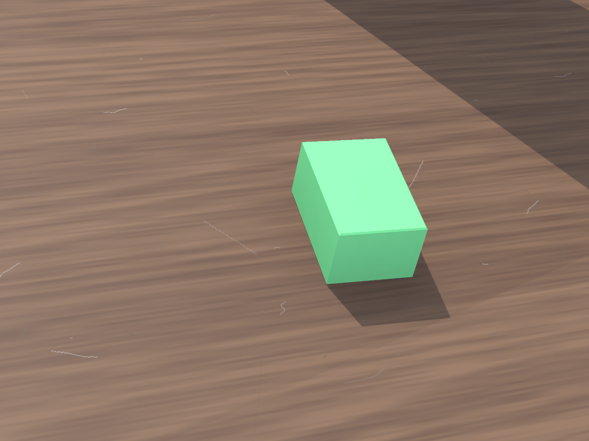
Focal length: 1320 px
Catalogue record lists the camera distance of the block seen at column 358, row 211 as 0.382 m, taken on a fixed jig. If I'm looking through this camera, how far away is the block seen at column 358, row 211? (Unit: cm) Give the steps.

Depth = 38.2 cm (as stated)
So the depth is 38.2 cm.
